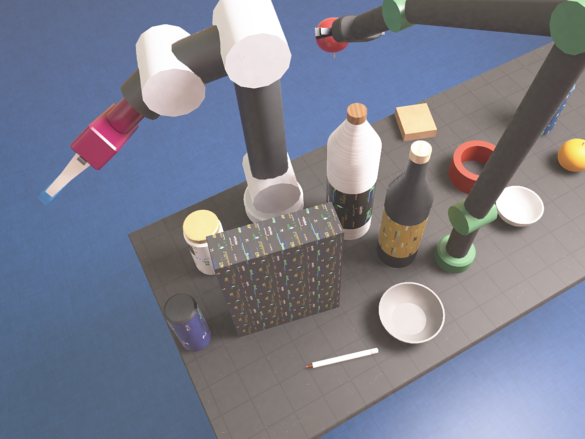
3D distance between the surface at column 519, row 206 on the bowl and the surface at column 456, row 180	13.2 cm
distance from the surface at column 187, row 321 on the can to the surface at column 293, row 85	179.5 cm
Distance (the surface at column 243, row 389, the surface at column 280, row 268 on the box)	25.4 cm
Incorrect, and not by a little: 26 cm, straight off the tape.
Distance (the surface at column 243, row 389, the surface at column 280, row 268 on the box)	26 cm
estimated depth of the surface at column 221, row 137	233.7 cm
